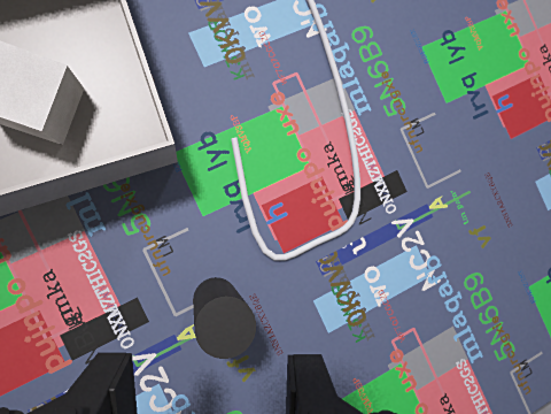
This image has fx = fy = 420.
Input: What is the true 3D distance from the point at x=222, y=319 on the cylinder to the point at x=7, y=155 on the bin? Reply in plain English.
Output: The 3D distance between the point at x=222, y=319 on the cylinder and the point at x=7, y=155 on the bin comes to 15.4 cm.
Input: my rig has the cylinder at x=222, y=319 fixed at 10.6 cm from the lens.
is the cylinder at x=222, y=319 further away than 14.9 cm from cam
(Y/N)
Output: N
